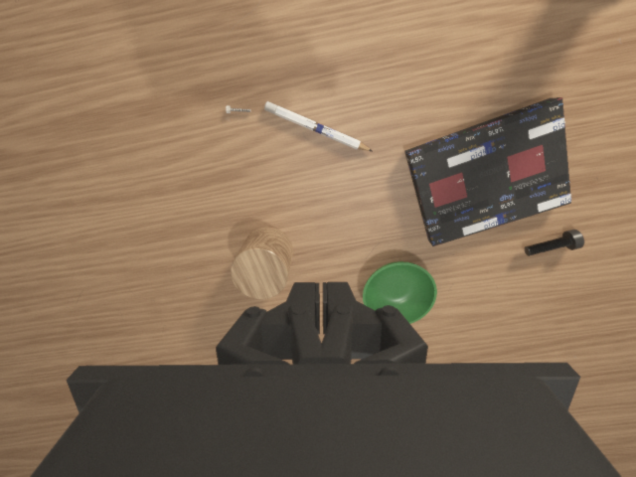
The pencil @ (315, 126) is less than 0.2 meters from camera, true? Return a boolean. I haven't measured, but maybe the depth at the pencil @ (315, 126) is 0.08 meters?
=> False.
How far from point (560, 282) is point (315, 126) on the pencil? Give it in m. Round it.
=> 0.35 meters.
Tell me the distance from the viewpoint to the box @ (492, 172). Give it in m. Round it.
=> 0.34 meters.
